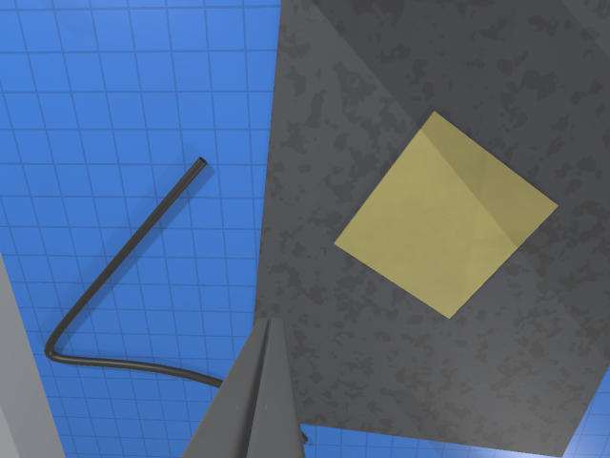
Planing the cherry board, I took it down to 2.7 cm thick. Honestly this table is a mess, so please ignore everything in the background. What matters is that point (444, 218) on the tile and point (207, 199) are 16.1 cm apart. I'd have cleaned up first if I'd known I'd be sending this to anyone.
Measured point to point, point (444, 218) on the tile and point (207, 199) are 16.1 cm apart.
